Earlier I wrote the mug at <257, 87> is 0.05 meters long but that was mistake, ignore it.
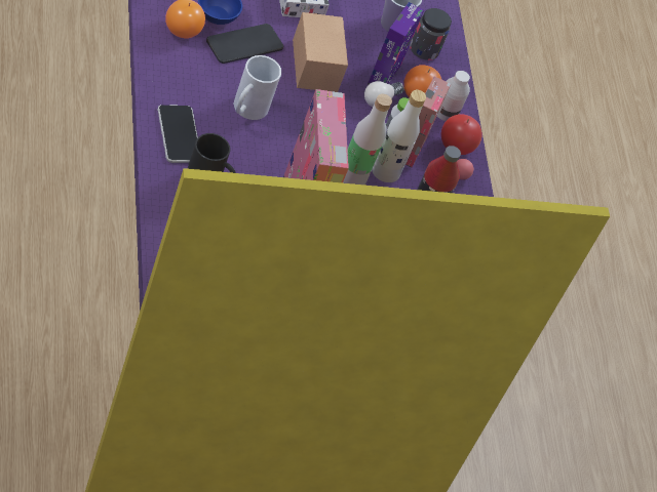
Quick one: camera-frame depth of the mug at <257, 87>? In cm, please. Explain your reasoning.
Physical span ≈ 13.0 cm
Edges: (247, 118), (267, 57)
Apparent span = √((267 - 247)² + (118 - 57)²) = 64 px
Focal length ≈ 1910 px
Distance from the camera = focal length × physical span / apparent span = 1910 × 13.0 / 64 = 388.0 cm
